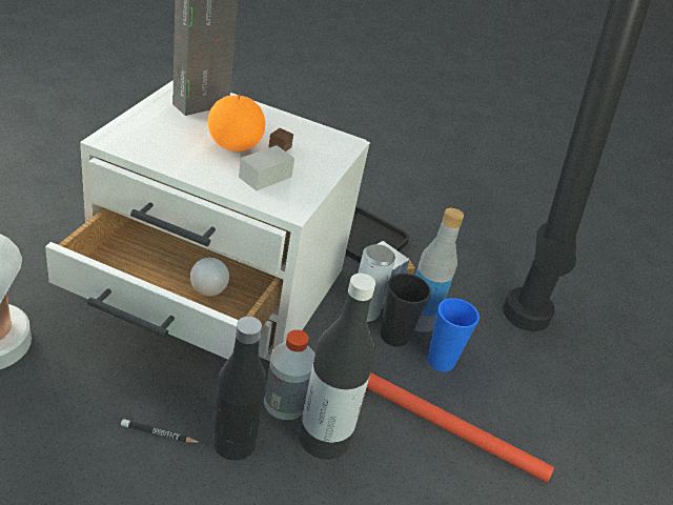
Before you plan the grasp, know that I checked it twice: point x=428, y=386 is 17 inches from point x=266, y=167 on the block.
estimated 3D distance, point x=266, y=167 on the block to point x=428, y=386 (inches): 17
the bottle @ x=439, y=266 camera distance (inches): 46
